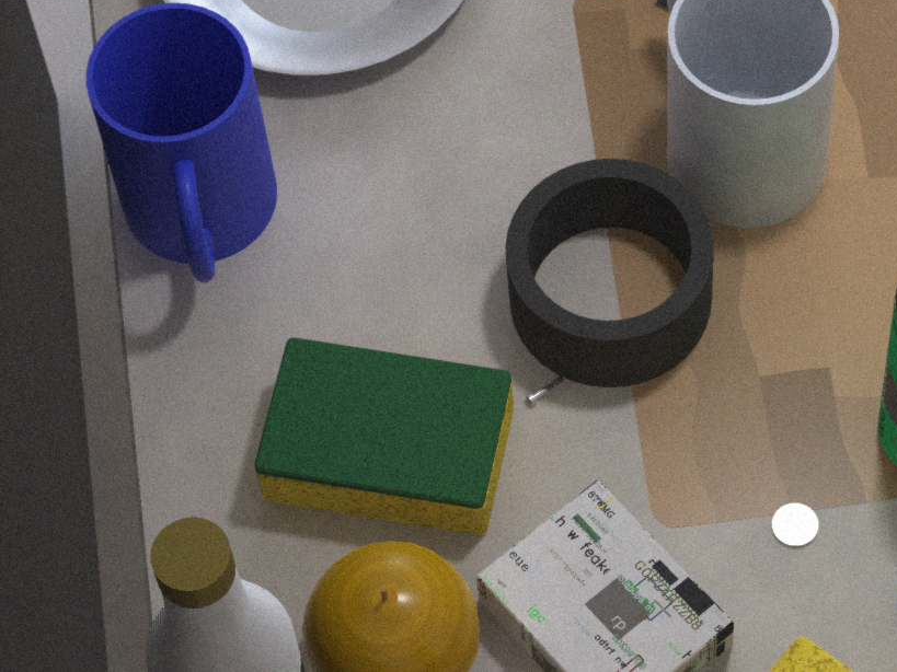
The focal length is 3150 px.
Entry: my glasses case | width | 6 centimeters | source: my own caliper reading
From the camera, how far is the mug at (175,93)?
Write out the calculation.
True size ≈ 7.3 cm
Endpoints: (108, 161), (263, 122)
Size in pixels = √((263 - 108)² + (161 - 122)²) = 160 px
Depth = focal length · true size / size in pixels = 3150 · 7.3 / 160 = 143.7 cm
